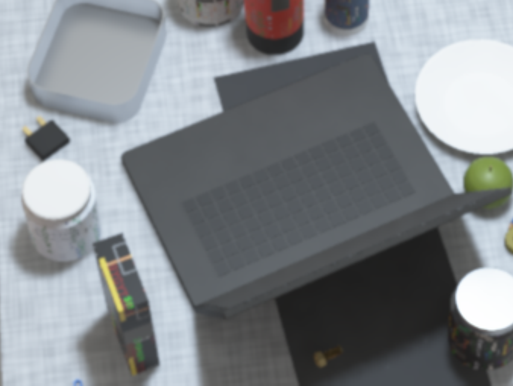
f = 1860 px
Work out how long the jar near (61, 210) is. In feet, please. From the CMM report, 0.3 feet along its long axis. 0.3 feet.
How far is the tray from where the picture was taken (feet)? The camera is 5.8 feet from the tray.
